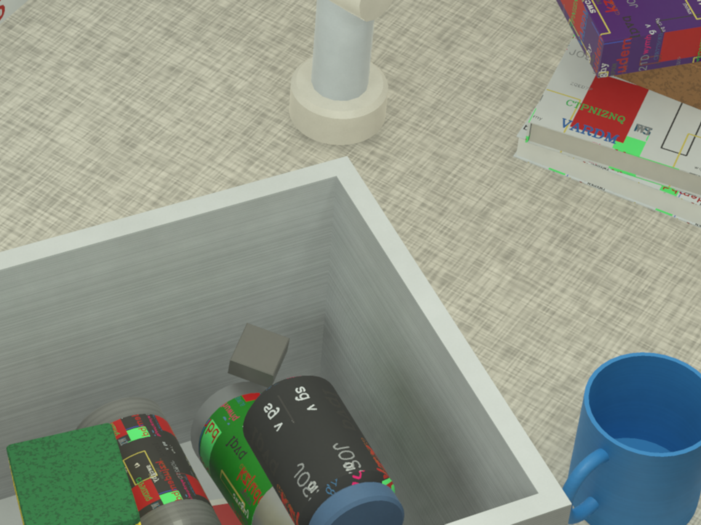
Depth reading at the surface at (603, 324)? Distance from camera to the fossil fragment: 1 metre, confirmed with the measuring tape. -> Maybe 1.86 metres.
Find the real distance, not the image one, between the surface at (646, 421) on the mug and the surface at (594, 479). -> Approximately 0.08 metres.
